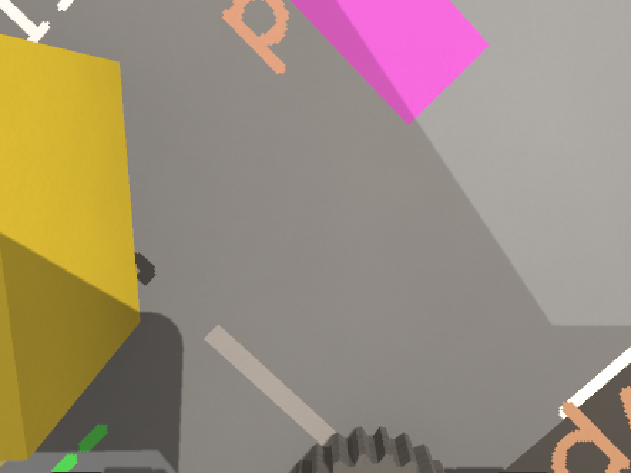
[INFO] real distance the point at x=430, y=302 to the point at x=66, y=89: 7.1 cm
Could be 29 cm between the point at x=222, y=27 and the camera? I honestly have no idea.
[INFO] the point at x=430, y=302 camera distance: 11.5 cm
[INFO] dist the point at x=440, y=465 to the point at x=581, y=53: 8 cm
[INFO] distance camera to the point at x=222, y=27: 10.5 cm
